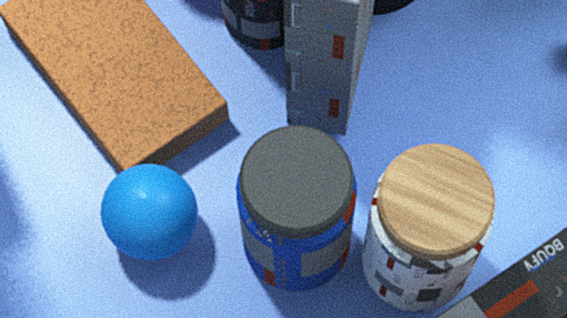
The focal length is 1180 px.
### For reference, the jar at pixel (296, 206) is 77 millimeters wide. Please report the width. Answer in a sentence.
It's 77 millimeters.

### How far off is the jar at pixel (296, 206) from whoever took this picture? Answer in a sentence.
That's 763 millimeters.

